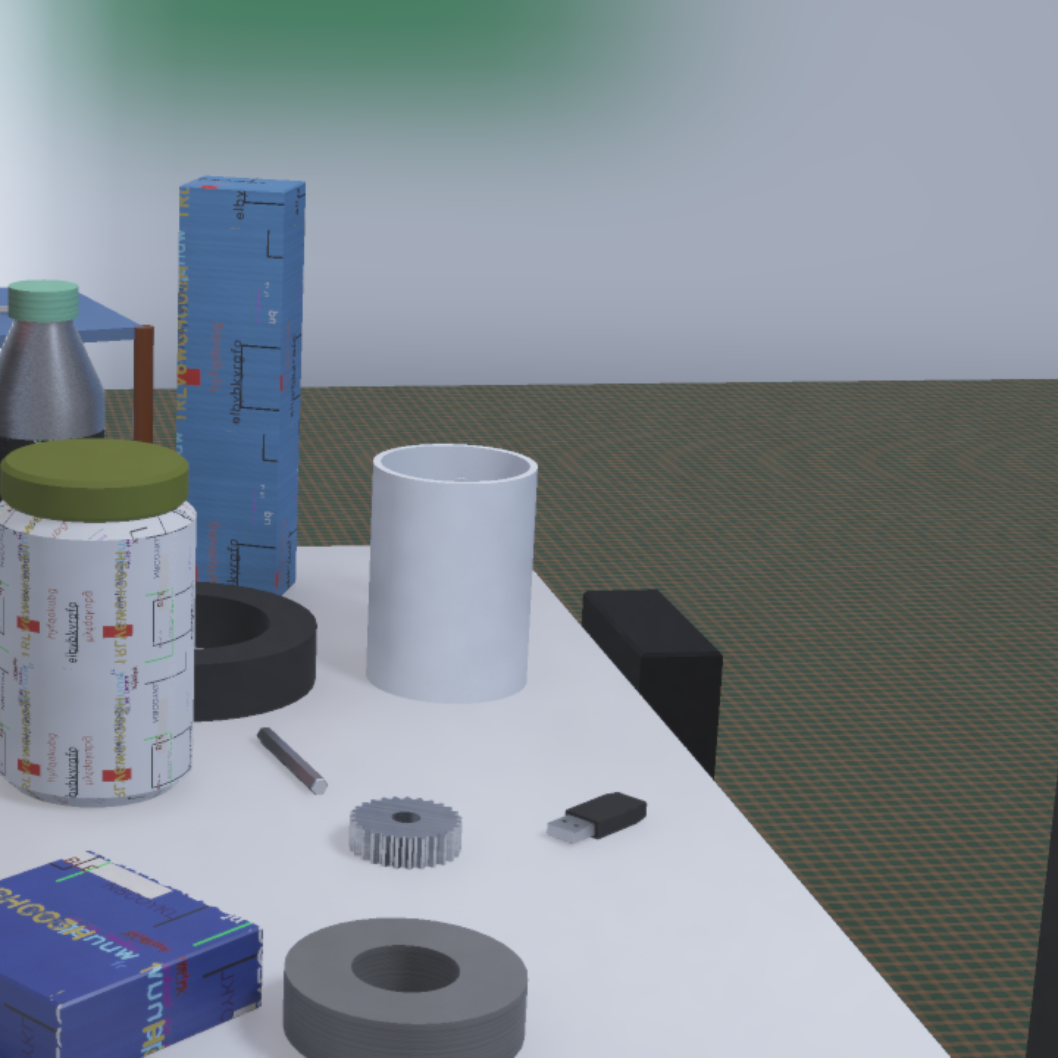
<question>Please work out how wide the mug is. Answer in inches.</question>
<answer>2.5</answer>
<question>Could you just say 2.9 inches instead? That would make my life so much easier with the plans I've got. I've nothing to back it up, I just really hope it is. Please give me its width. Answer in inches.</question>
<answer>2.5</answer>
